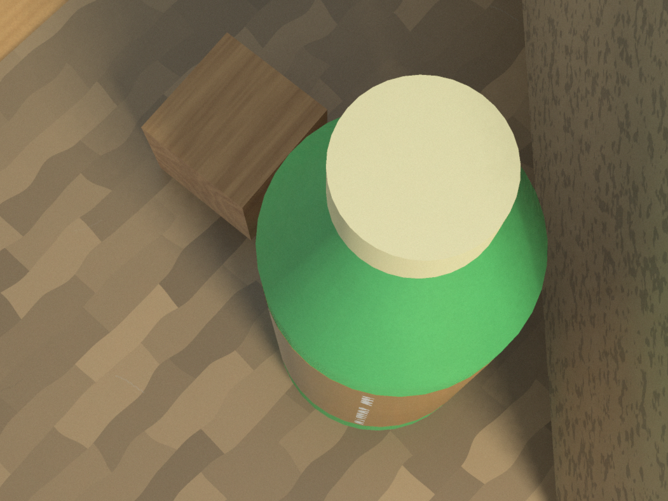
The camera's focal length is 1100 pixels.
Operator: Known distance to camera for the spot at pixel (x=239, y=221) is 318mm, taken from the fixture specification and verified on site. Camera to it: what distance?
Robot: 318mm
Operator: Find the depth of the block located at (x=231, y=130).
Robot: 301mm
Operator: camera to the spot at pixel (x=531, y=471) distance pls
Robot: 316mm
